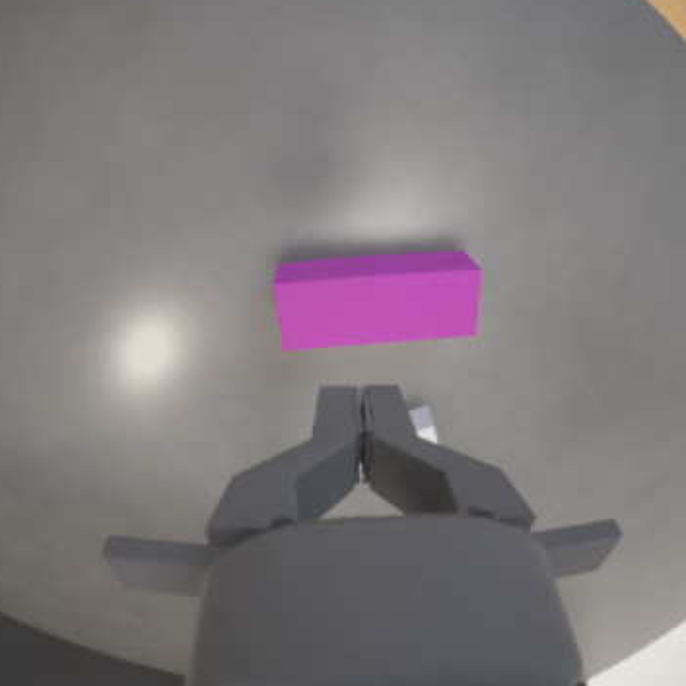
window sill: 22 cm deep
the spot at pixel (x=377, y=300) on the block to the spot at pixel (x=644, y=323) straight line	21 cm.
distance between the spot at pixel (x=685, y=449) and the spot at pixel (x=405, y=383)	33 cm.
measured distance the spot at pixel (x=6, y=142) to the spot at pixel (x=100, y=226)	8 cm.
